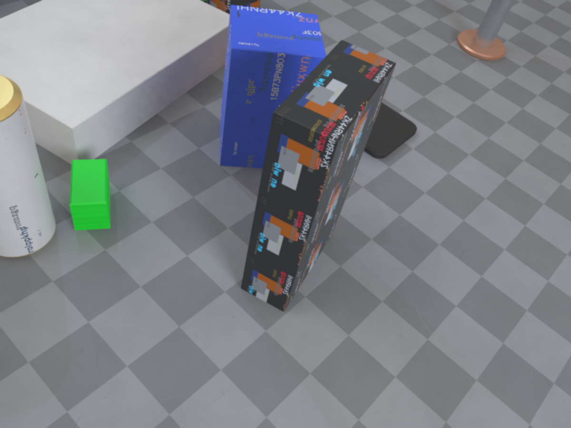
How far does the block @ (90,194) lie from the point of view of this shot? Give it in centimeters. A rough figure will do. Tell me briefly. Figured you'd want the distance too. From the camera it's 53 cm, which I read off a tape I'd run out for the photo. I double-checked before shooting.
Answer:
Using the given value, 53 cm.
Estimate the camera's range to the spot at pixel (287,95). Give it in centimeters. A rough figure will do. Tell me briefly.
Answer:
The camera is 57 cm from the spot at pixel (287,95).
